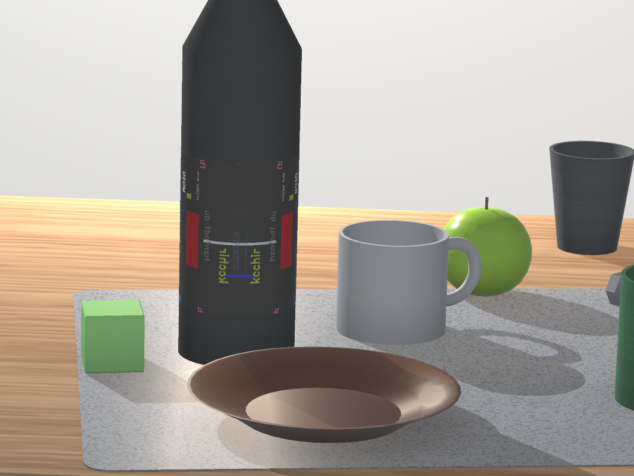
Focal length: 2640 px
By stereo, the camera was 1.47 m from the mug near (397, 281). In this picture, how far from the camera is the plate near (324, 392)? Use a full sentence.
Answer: The camera sees the plate near (324, 392) at a depth of 1.38 m.
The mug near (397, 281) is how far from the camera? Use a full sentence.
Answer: The range from the camera to the mug near (397, 281) is 1.47 m.
